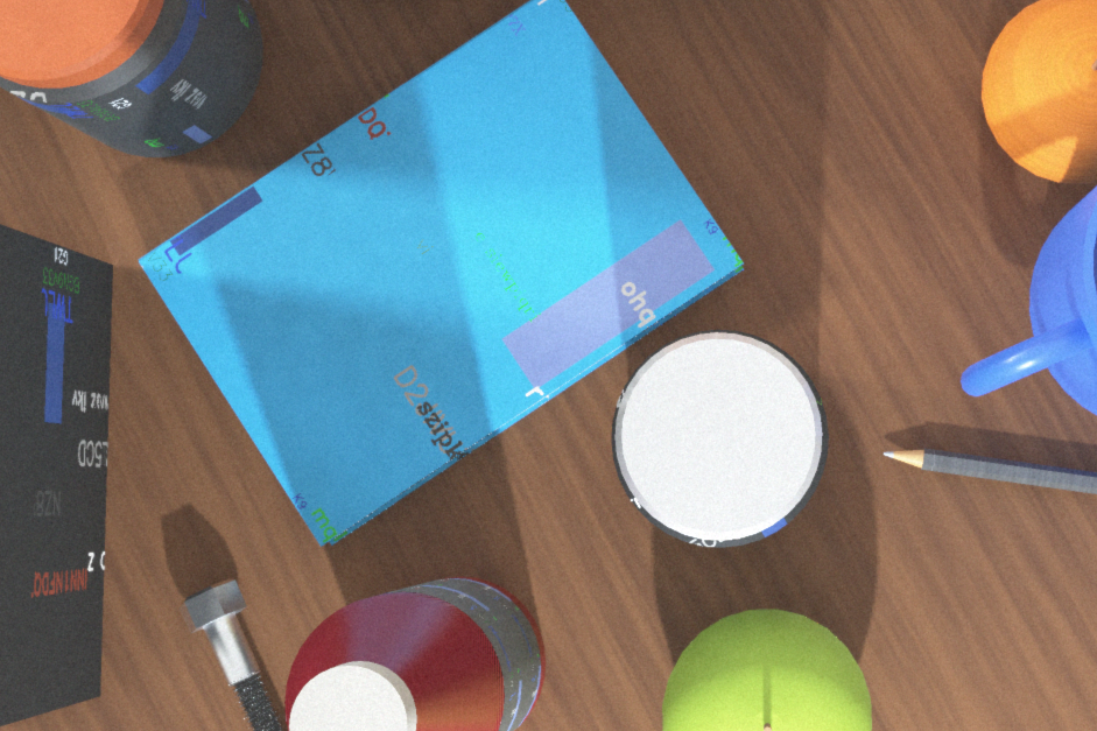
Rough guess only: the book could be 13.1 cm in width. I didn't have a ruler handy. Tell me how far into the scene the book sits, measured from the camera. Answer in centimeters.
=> 62.5
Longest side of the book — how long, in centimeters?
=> 17.4
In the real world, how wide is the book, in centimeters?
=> 12
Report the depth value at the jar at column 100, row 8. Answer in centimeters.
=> 53.6
